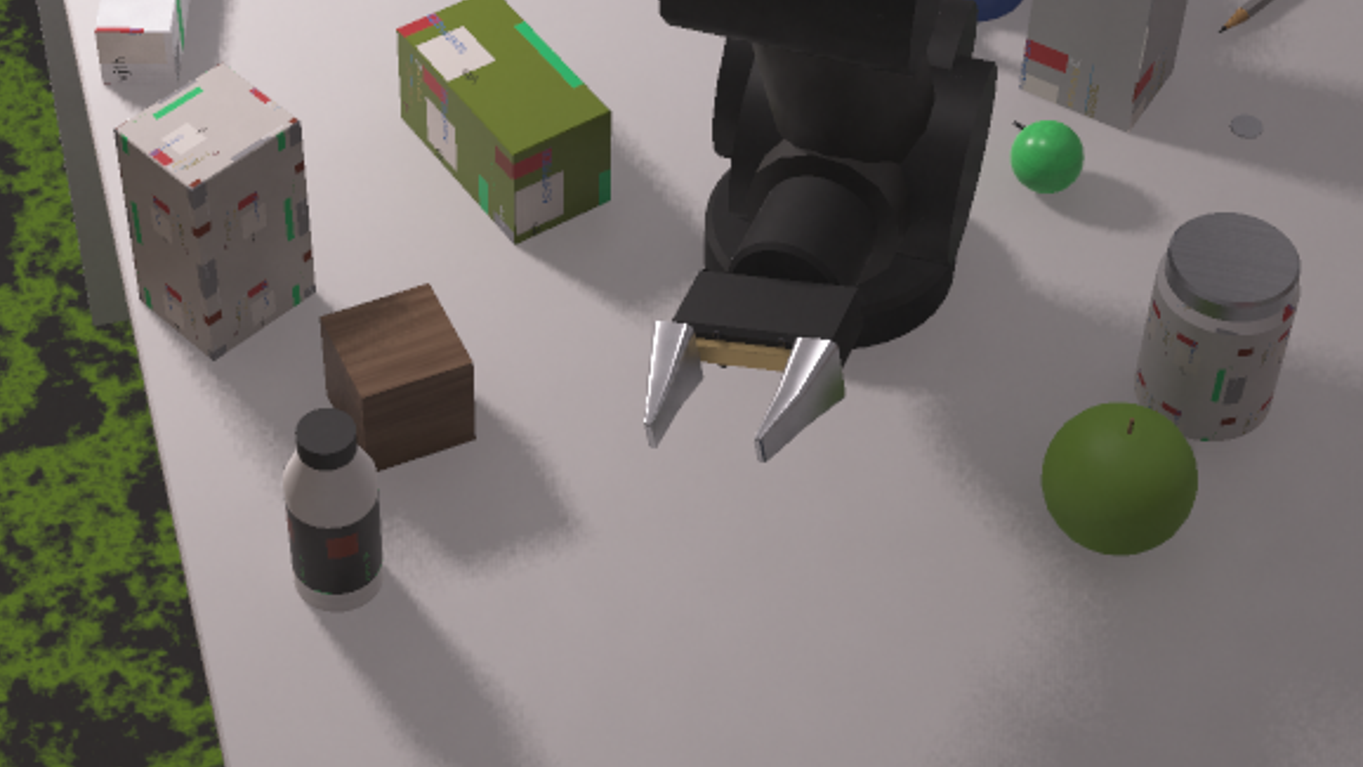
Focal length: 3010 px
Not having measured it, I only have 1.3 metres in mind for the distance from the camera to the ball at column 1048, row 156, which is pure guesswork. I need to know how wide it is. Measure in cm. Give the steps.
Distance: about 174.3 cm
Edges: (1021, 182), (1071, 132)
Size in pixels = sqrt((1071 - 1021)^2 + (182 - 132)^2) = 71 px
Physical size = distance * size in pixels / focal length = 174.3 * 71 / 3010 = 4.1 cm
